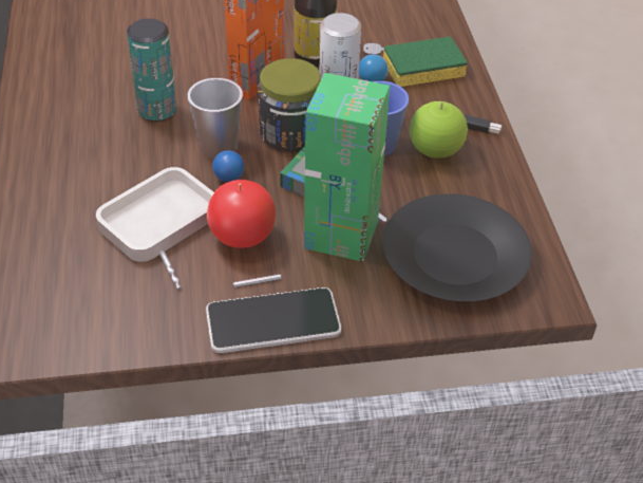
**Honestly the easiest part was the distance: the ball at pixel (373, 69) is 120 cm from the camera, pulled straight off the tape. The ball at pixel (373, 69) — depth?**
120 cm

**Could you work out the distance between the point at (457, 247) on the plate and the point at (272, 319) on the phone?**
Roughly 21.6 cm

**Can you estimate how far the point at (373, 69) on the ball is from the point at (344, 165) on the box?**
Roughly 30.5 cm

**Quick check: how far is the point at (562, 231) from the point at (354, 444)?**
Roughly 159.4 cm

